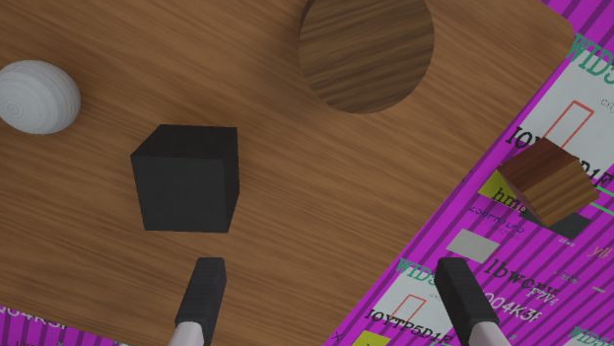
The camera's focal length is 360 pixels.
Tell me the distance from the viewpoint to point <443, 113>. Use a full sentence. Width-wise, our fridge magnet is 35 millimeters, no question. The depth of point <443, 113> is 226 millimeters.
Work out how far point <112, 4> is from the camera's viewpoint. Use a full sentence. Point <112, 4> is at a depth of 194 millimeters.
